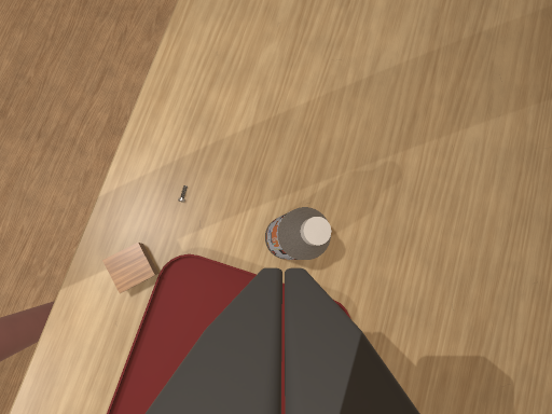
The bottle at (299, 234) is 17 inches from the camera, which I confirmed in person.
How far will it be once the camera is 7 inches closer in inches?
10 inches

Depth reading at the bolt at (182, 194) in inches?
Around 21 inches

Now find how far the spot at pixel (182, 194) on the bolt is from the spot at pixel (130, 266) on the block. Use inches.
Around 5 inches

